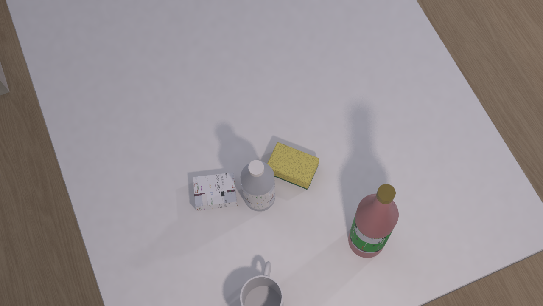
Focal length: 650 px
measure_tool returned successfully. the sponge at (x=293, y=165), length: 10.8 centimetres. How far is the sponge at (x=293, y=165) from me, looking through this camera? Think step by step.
Physical size = 10.8 cm, as given
Edges: (270, 156), (314, 174)
Apparent size = sqrt((314 - 270)**2 + (174 - 156)**2) = 48 px
Distance from the camera = focal length * physical size / apparent size = 650 * 10.8 / 48 = 146.3 cm
